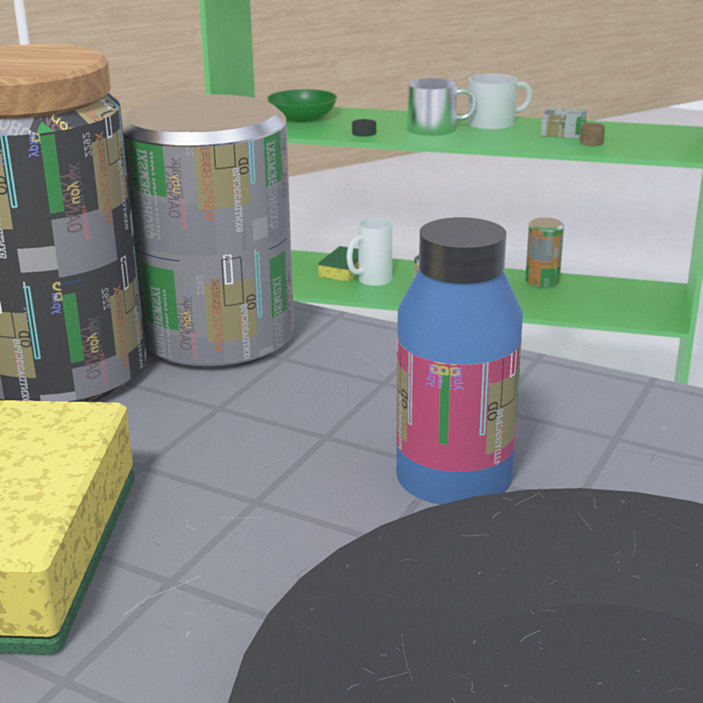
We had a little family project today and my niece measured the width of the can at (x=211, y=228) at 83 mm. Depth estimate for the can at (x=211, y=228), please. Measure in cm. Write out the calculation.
Physical span = 8.3 cm, as given
Edges: (134, 239), (290, 223)
Apparent span = sqrt((290 - 134)^2 + (239 - 223)^2) = 157 px
Focal length: about 1110 px
Depth = focal length * physical span / apparent span = 1110 * 8.3 / 157 = 58.7 cm
